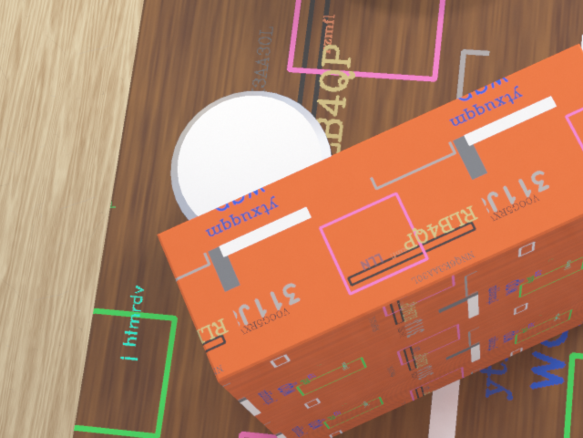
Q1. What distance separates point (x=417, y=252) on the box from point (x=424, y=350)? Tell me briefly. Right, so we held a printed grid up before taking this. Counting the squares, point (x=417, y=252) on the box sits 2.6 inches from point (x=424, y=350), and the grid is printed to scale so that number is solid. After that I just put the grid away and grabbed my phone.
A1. Straight-line distance, point (x=417, y=252) on the box to point (x=424, y=350): 2.6 inches.

